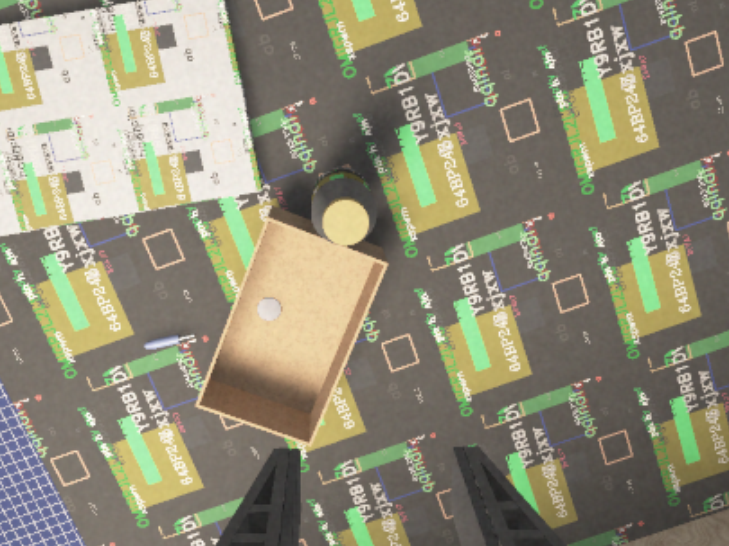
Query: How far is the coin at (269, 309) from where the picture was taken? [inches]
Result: It's about 23 inches away.
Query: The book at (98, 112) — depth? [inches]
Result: Somewhere near 21 inches.
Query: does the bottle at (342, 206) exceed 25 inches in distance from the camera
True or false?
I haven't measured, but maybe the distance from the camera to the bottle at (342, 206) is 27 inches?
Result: False
